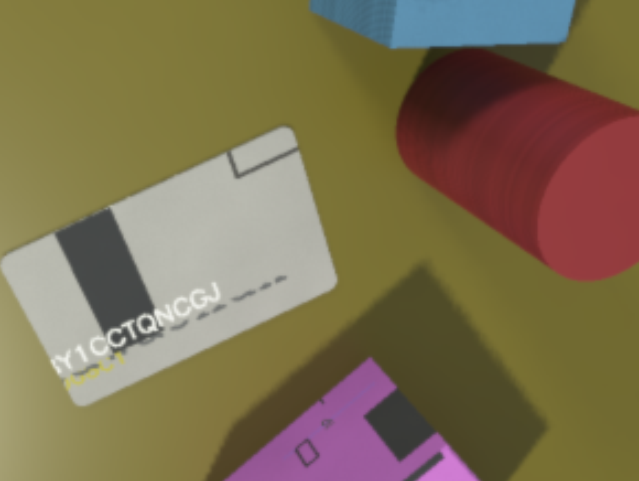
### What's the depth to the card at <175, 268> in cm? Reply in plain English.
25.3 cm.

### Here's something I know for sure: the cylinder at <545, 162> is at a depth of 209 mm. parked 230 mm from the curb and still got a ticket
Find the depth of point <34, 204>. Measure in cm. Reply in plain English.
The depth is 22.9 cm.

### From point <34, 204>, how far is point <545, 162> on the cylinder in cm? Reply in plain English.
I get 12.2 cm.

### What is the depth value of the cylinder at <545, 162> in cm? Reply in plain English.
From what you told me, 20.9 cm.

